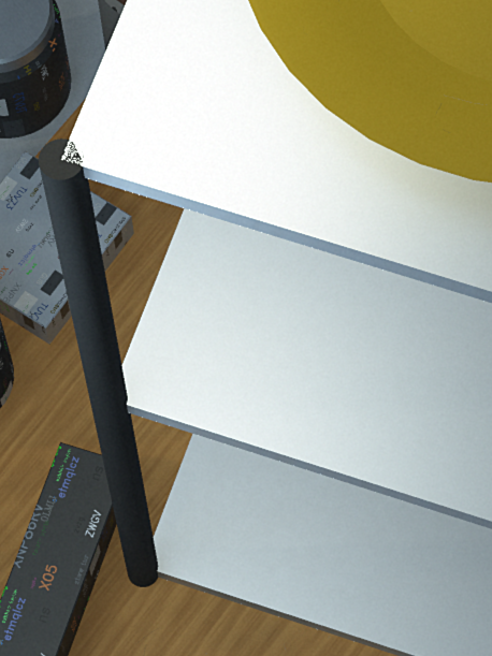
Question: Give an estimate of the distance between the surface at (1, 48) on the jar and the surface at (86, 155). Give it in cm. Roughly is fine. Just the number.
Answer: 54

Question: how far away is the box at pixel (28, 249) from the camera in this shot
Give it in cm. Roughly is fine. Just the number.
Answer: 170

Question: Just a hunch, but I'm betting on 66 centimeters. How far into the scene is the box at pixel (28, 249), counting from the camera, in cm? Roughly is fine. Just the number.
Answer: 170

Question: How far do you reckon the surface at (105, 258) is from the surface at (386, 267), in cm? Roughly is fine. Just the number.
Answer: 60

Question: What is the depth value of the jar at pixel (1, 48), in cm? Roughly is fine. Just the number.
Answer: 167

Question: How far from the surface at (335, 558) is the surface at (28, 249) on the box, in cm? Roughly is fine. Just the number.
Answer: 27

